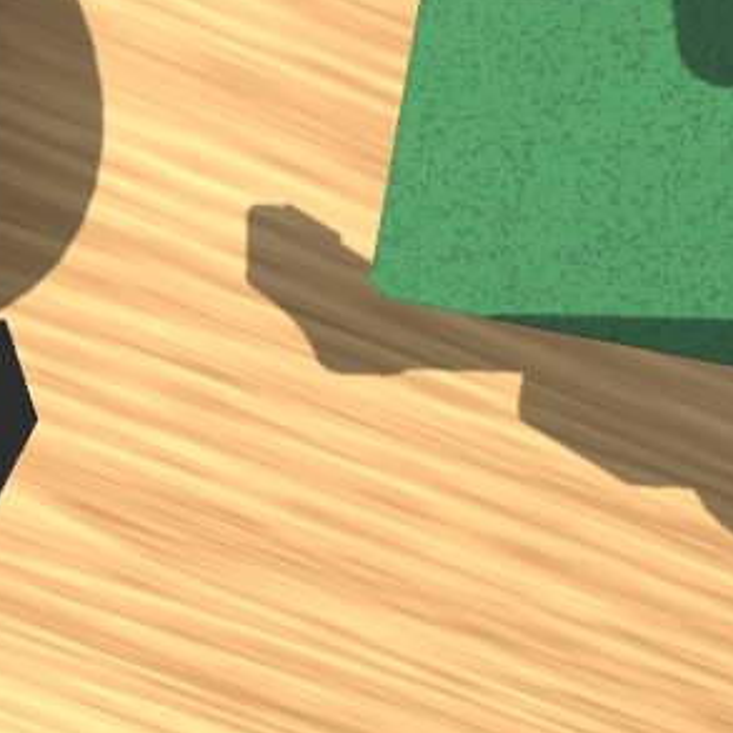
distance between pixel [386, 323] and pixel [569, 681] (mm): 94
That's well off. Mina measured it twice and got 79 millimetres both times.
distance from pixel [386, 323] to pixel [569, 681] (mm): 79
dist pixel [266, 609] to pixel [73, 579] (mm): 37
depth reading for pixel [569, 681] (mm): 167
